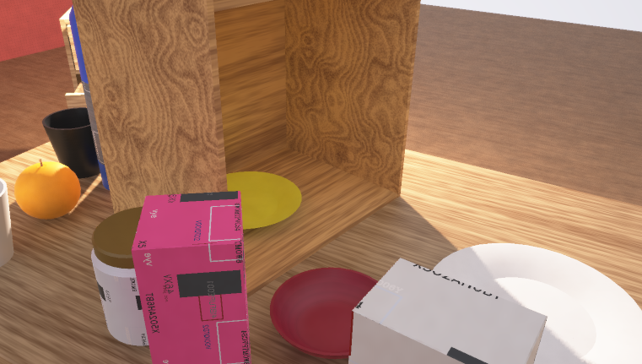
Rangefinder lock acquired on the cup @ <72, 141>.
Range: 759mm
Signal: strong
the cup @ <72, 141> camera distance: 759mm
